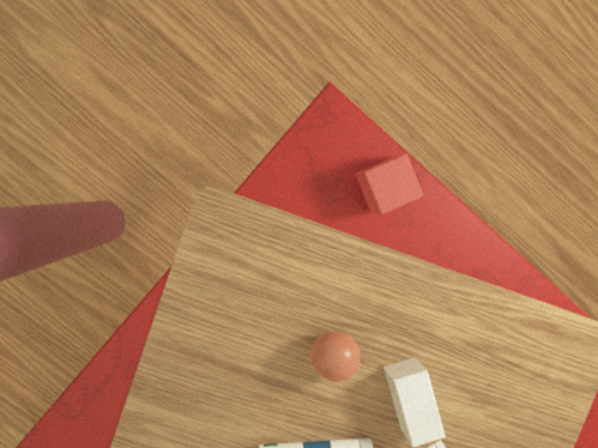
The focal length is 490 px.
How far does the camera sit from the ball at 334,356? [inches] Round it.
15 inches
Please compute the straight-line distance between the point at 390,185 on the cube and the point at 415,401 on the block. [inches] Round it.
7 inches
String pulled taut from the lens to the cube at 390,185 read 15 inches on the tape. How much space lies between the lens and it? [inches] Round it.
15 inches
